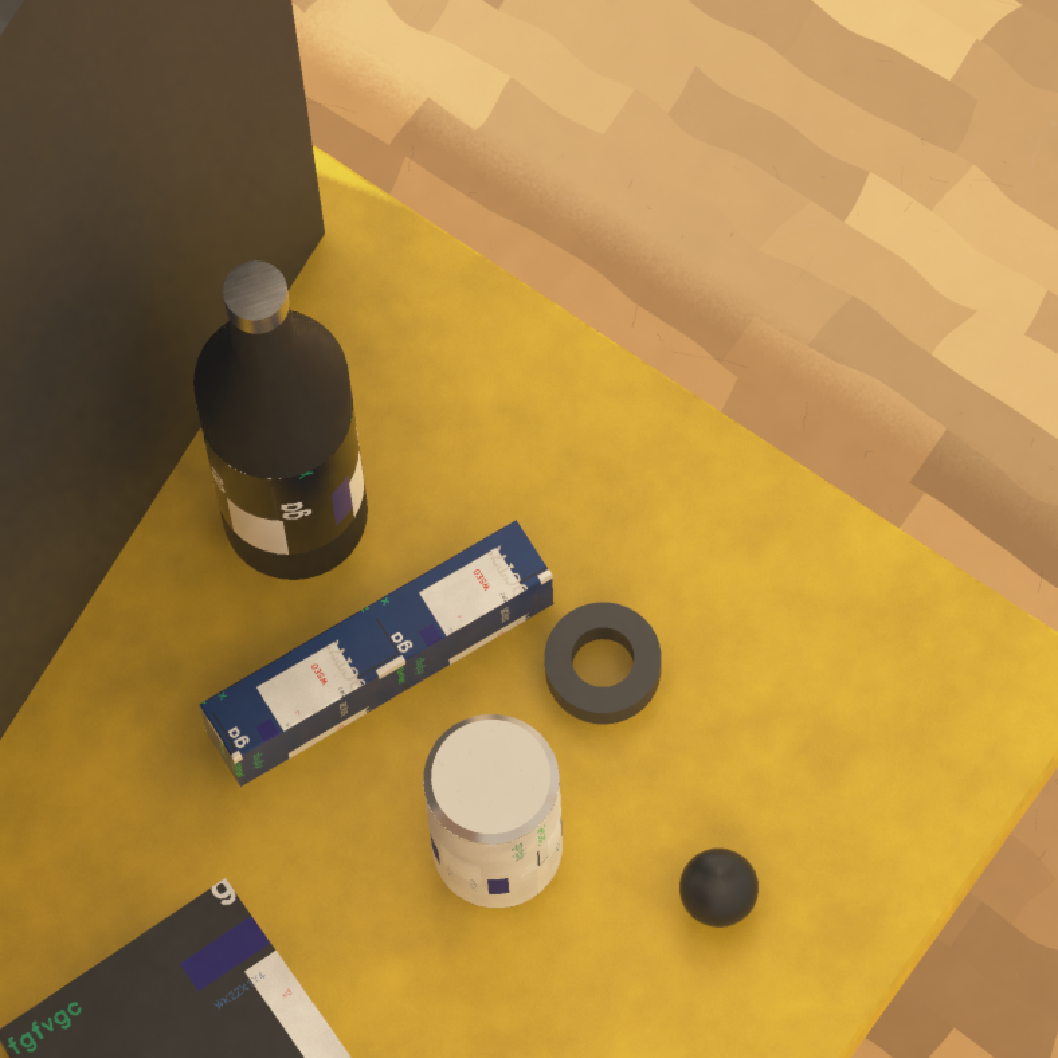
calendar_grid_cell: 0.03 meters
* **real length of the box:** 0.19 meters
